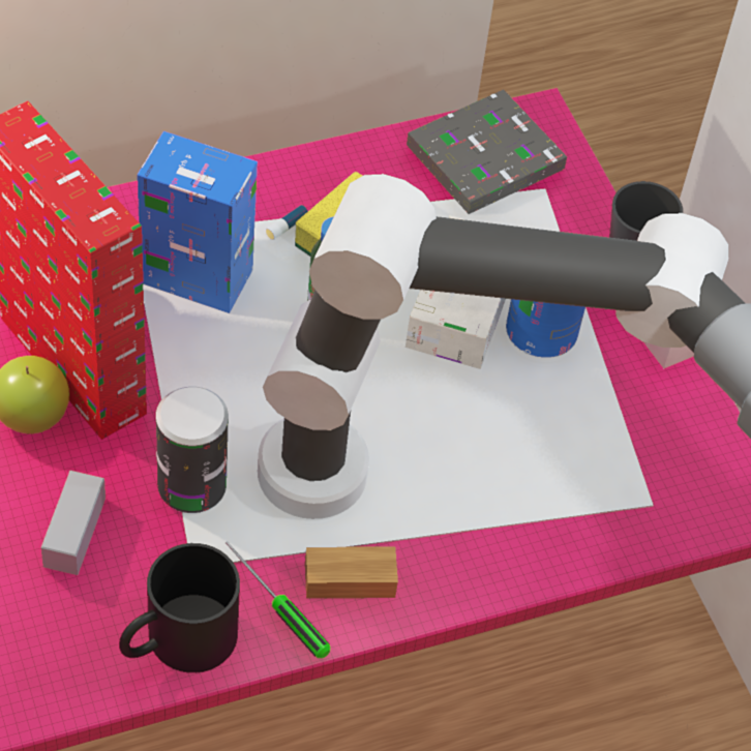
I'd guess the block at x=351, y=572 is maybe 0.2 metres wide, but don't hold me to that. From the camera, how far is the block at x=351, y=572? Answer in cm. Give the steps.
Actual size ≈ 4.6 cm
Endpoints: (351, 548), (351, 597)
Apparent size = 597 − 548 = 49 px
Focal length ≈ 2030 px
Depth = focal length × actual size / apparent size = 2030 × 4.6 / 49 = 190.6 cm
